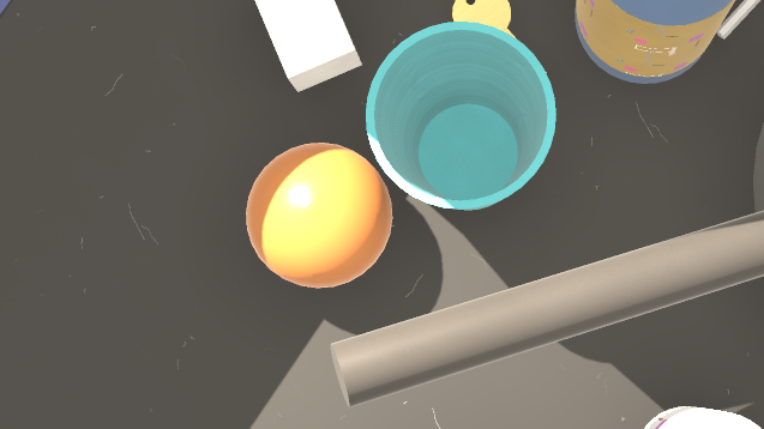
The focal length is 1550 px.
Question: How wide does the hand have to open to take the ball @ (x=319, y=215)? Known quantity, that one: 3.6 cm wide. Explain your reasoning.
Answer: Actual size = 3.6 cm (your figure)
There's nothing to calculate: the width is 3.6 cm.
